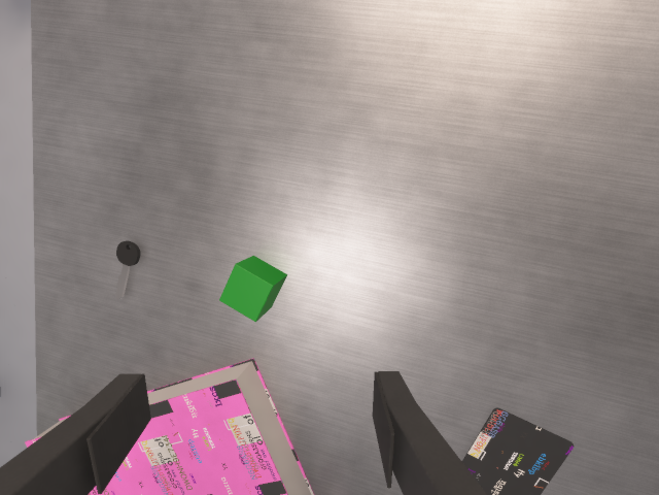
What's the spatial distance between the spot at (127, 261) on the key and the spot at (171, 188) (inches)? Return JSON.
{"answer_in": 2.8}
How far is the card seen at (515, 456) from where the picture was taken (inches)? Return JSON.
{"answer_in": 8.8}
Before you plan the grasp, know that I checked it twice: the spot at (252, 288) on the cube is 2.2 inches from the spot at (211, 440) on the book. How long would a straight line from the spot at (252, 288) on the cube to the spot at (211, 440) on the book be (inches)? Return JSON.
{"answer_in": 2.2}
